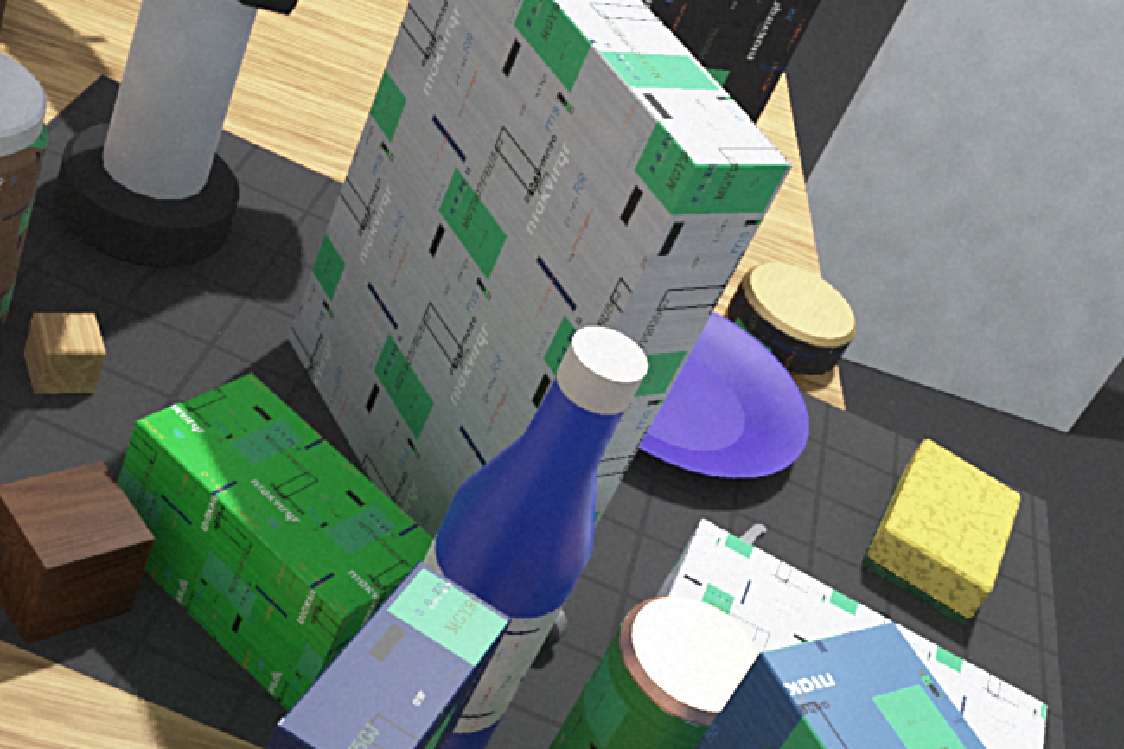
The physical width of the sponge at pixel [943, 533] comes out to 0.074 metres.
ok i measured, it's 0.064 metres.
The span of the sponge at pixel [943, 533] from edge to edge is 0.064 metres.
